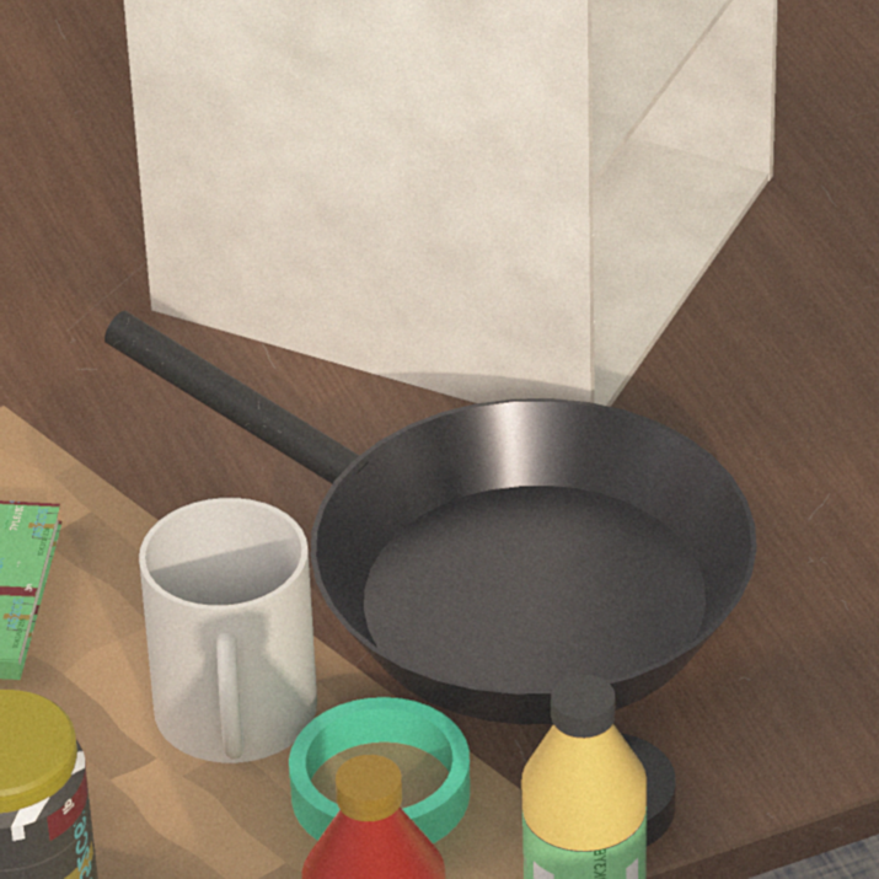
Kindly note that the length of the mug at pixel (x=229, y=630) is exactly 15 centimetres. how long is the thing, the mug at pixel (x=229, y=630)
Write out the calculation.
Physical span = 15.0 cm (from the question)
Answer: 15.0 cm
